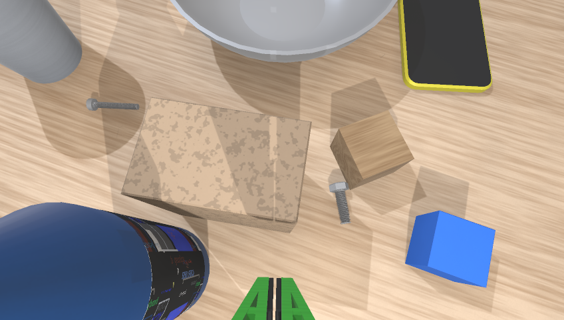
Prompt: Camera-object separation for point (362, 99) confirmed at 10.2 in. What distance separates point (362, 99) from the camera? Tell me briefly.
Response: The distance from the camera to point (362, 99) is 10.2 in.

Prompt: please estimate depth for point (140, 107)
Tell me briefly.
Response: The range from the camera to point (140, 107) is 10 in.

